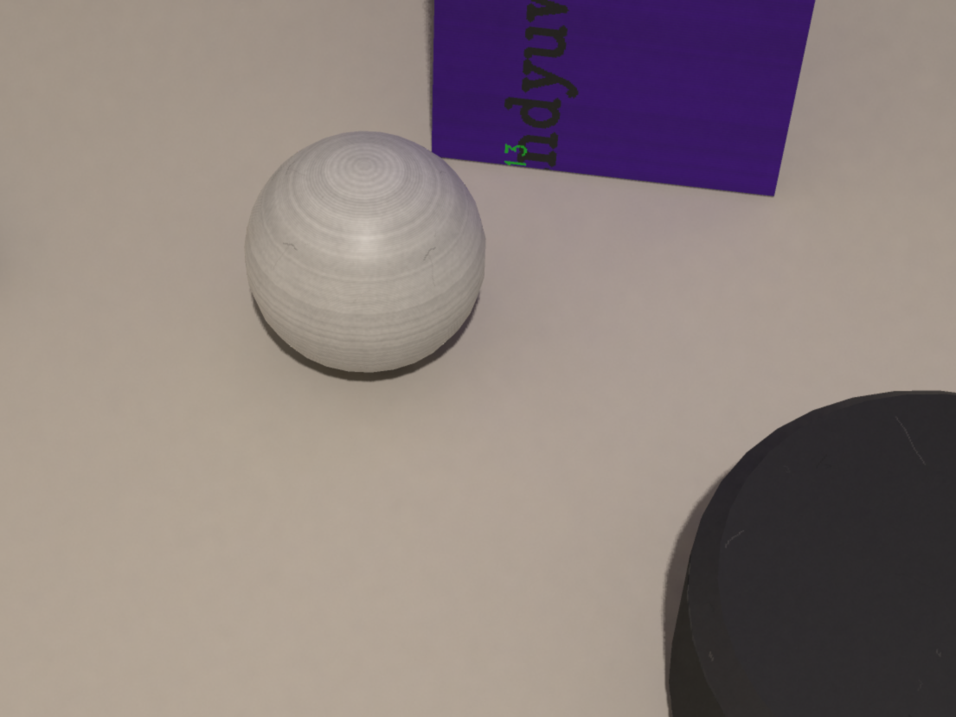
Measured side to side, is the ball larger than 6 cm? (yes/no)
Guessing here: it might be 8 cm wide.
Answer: No
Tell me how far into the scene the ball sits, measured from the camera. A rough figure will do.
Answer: 33 cm
